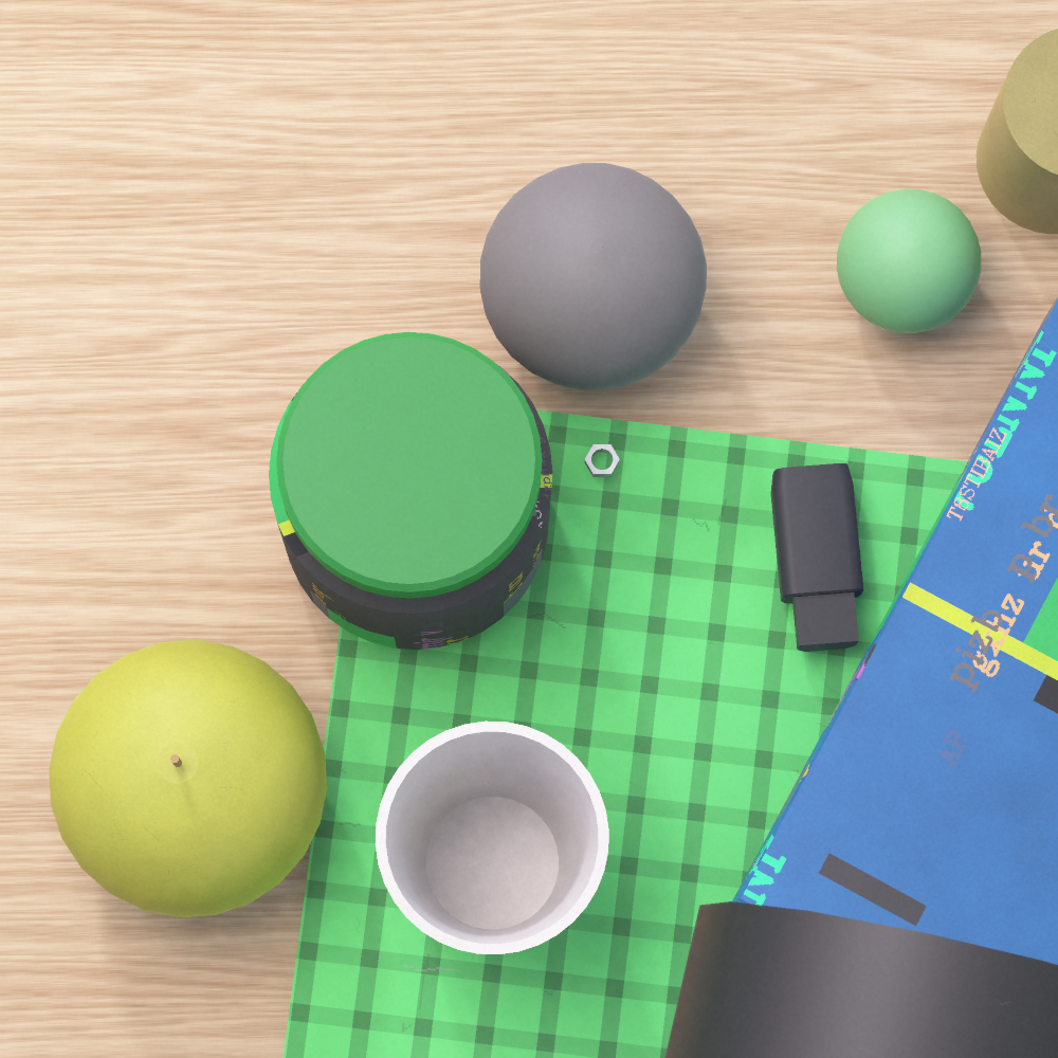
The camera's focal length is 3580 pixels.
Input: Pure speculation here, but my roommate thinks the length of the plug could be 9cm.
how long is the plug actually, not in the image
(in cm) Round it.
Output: Roughly 6cm
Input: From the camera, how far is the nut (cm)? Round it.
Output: Roughly 113cm
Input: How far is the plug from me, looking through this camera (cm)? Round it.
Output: Roughly 112cm
